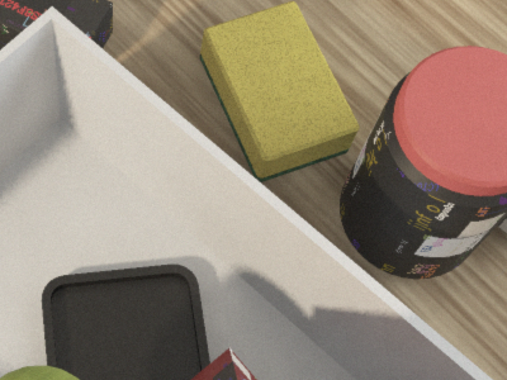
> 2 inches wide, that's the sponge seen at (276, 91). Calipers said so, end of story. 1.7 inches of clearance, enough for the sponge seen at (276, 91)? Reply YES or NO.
NO
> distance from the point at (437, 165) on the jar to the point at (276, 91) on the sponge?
approx. 4.5 inches
